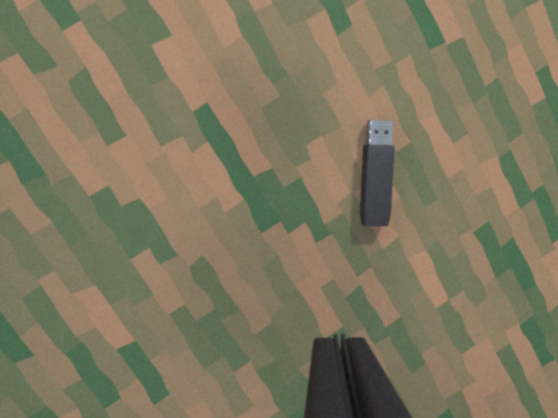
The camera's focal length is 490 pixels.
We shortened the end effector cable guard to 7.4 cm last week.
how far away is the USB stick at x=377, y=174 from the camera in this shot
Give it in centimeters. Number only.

23.8

